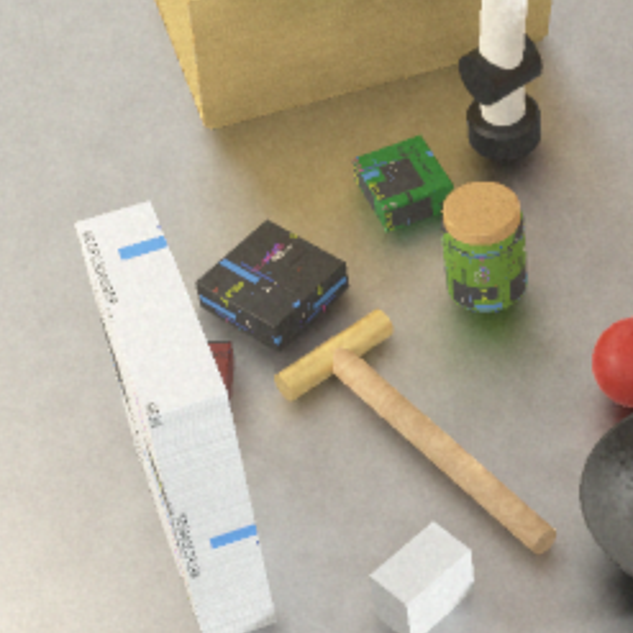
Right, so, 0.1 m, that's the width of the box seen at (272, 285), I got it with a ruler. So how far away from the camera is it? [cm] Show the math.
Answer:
Physical span = 10.0 cm (your figure)
Edges: (231, 323), (313, 246)
Apparent span = √((313 − 231)² + (323 − 246)²) = 112 px
Focal length ≈ 2230 px
Depth = focal length × physical span / apparent span = 2230 × 10.0 / 112 = 199.1 cm
